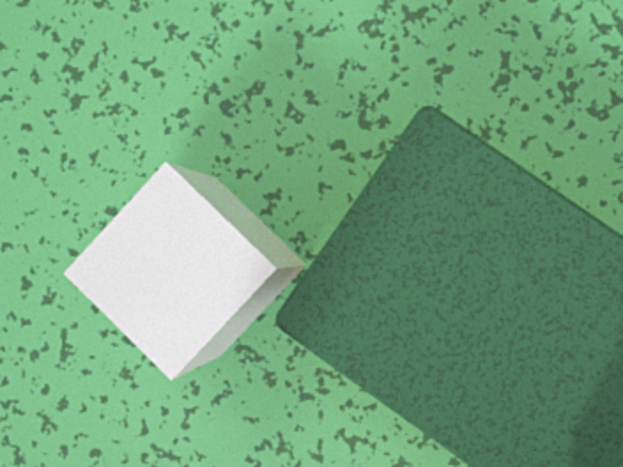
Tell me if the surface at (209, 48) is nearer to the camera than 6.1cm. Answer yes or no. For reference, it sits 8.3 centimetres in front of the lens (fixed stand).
no
